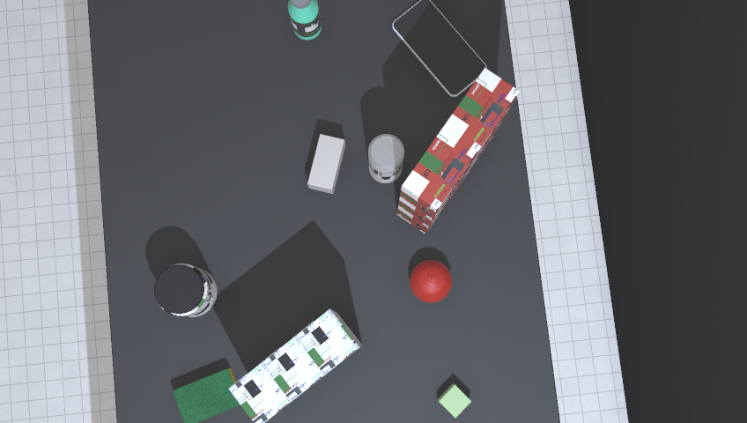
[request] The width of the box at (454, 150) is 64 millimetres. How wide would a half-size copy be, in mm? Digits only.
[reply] 32
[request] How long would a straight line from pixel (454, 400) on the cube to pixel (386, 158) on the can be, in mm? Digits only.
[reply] 413
